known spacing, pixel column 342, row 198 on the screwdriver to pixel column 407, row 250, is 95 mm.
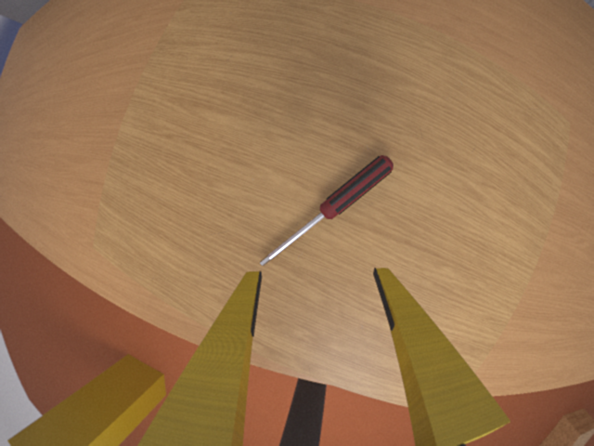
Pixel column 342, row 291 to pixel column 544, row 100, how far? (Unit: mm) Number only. 391
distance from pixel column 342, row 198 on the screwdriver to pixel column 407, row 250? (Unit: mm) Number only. 95
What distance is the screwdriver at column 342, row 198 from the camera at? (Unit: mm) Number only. 249
